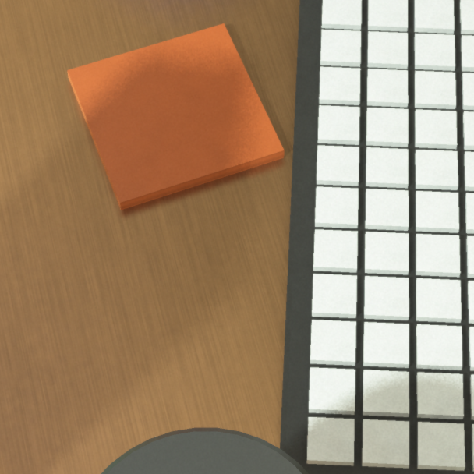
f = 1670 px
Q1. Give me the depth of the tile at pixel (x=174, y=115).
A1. Around 66.8 centimetres

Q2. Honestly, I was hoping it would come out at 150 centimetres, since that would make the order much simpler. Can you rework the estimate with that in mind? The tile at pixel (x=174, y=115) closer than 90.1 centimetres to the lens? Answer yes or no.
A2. Yes

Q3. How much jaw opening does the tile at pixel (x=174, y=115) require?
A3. Around 6.8 centimetres

